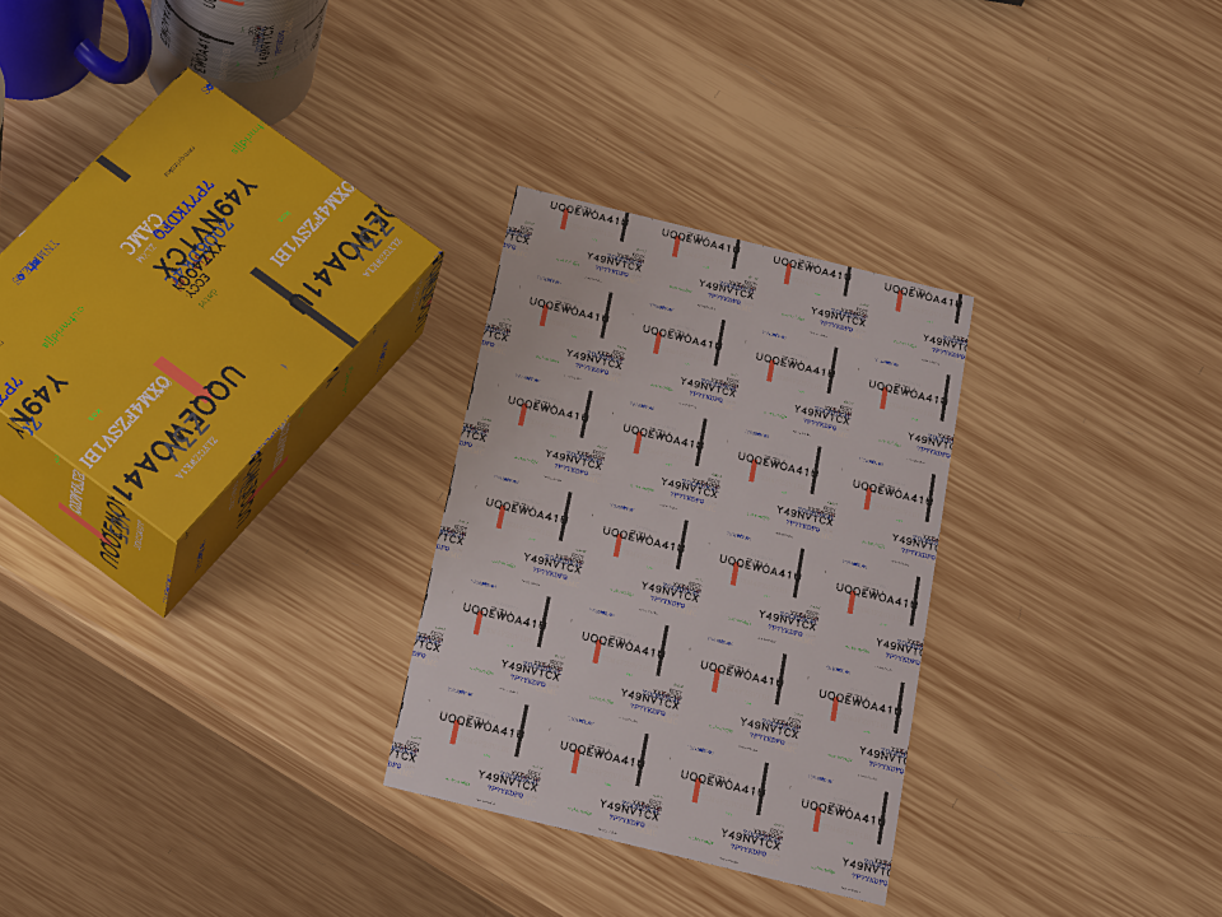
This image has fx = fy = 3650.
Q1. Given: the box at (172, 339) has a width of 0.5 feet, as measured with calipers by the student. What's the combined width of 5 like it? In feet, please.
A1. 2.5 feet

